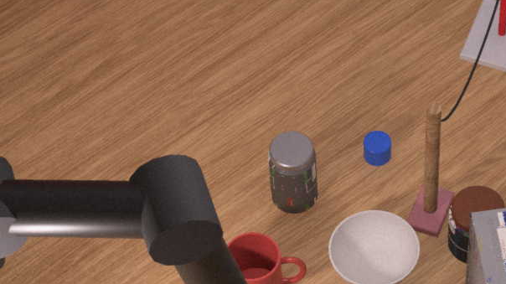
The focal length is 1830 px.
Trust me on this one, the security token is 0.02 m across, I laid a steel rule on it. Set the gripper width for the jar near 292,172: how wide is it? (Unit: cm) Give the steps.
Depth ≈ 275.3 cm
Endpoints: (270, 173), (316, 170)
Span in the image = √((316 - 270)² + (173 - 170)²) = 46 px
Real span = depth · span in the image / focal length = 275.3 · 46 / 1830 = 6.9 cm
